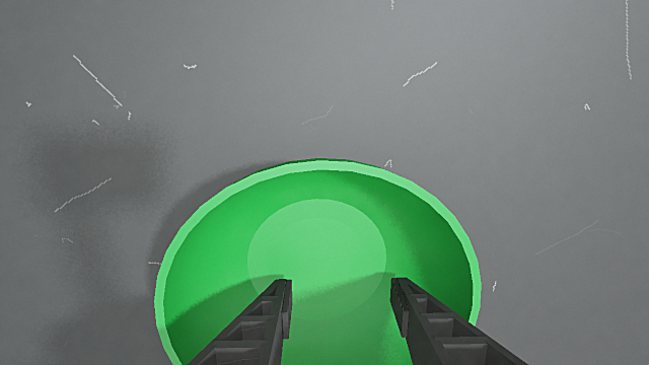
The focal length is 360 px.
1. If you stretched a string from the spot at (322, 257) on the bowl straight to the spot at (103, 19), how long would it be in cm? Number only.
12.7
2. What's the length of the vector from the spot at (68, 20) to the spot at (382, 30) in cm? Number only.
11.5
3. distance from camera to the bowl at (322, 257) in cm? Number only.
16.6
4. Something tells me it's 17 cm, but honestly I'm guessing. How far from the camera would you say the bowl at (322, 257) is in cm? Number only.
16.6
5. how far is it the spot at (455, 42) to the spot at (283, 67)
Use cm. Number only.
6.8
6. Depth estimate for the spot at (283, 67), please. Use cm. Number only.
14.1
